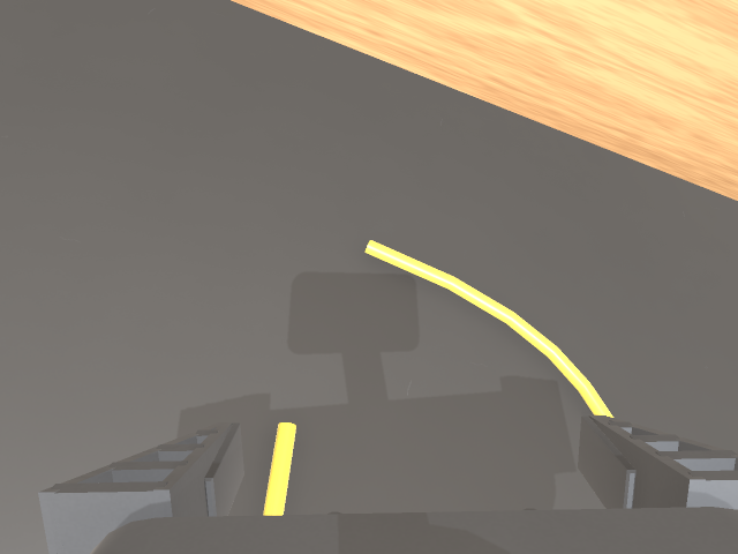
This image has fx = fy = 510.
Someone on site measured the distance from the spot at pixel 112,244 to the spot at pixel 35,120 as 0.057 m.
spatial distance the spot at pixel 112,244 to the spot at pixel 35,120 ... 0.057 m
